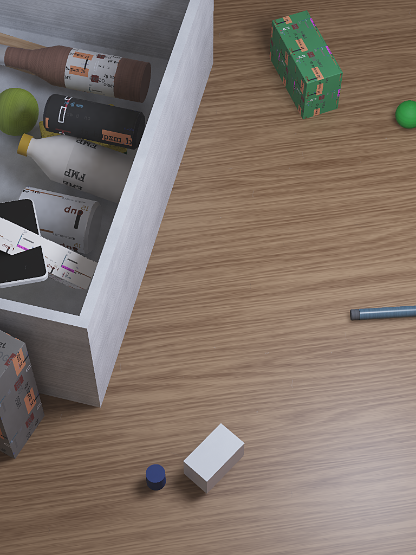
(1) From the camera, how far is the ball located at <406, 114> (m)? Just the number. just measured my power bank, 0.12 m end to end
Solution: 1.82
